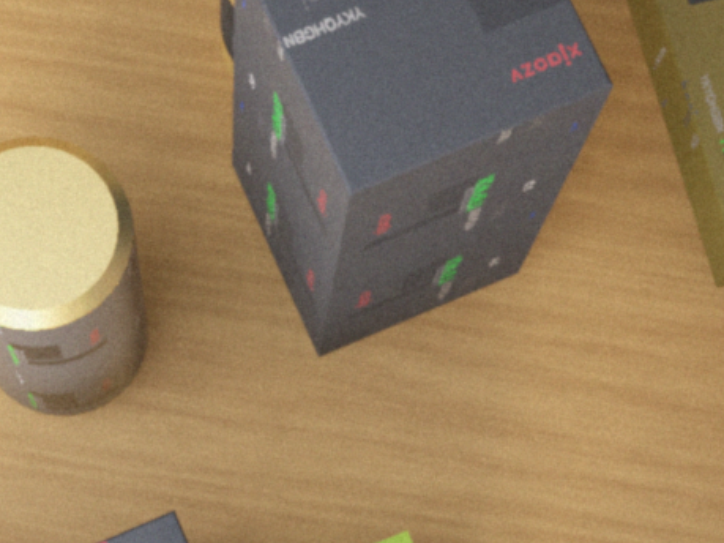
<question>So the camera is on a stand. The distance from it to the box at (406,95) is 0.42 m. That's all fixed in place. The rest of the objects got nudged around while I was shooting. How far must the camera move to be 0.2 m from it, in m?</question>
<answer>0.22 m</answer>
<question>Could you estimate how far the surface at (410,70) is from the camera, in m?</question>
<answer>0.421 m</answer>
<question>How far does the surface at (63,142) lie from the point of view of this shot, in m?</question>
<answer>0.46 m</answer>
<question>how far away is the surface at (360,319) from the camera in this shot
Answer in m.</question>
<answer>0.529 m</answer>
